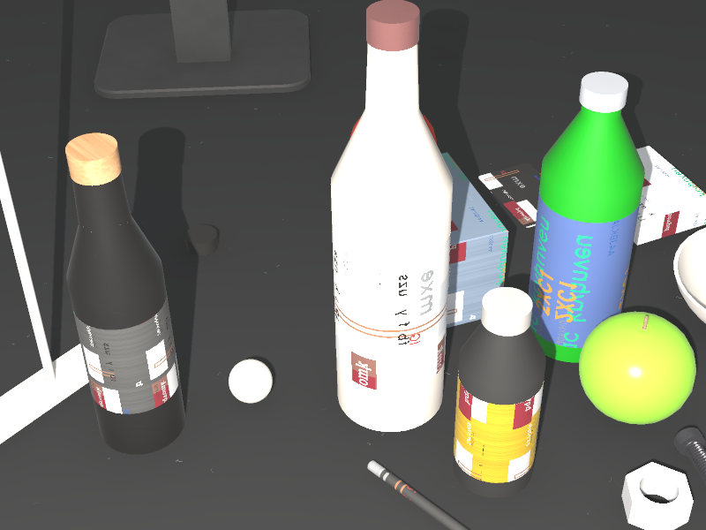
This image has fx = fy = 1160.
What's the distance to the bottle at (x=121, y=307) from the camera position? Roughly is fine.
71 cm.
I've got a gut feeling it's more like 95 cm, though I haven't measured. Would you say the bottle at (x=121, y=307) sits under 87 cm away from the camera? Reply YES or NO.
YES.
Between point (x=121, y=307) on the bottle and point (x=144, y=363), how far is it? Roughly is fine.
5 cm.
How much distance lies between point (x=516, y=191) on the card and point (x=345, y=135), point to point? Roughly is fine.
18 cm.
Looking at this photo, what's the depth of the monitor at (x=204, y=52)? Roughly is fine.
119 cm.
